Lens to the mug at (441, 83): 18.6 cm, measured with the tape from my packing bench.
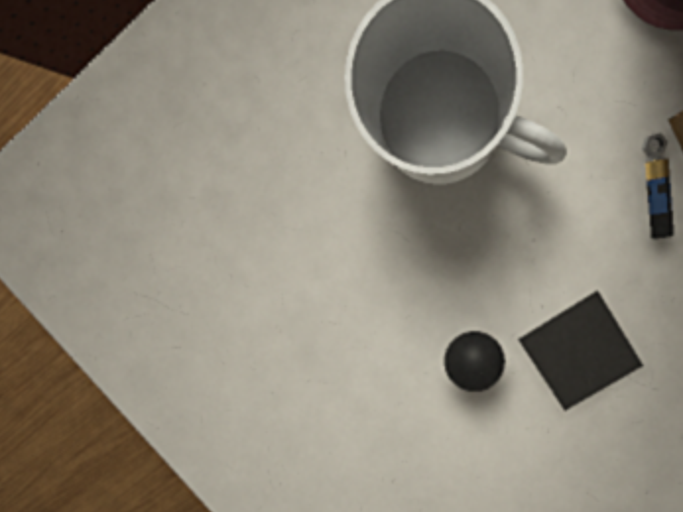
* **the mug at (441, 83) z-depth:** 18.6 cm.
